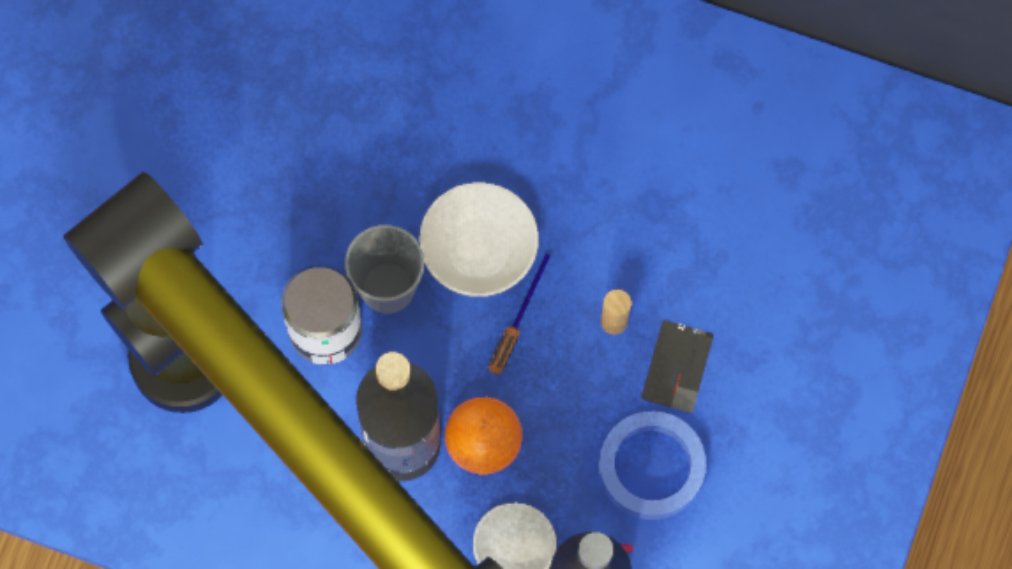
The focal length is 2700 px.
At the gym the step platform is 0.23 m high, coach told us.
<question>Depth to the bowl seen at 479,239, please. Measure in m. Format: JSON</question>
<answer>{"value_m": 2.74}</answer>
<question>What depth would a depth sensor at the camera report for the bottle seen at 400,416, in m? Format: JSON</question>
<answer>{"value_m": 2.48}</answer>
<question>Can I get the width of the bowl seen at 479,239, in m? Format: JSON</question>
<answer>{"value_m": 0.11}</answer>
